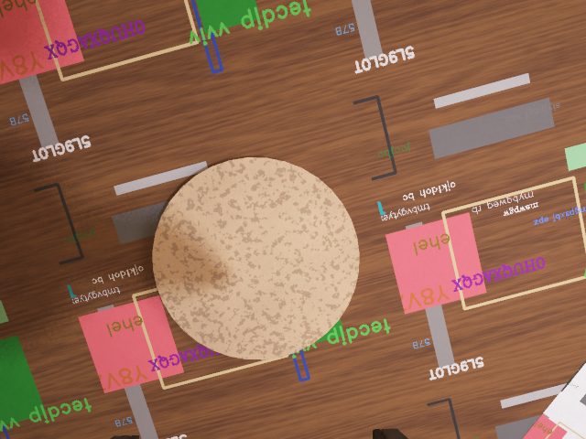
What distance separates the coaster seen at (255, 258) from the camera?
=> 20.9 centimeters
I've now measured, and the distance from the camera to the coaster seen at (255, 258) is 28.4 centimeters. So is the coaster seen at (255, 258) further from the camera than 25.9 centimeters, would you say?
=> yep
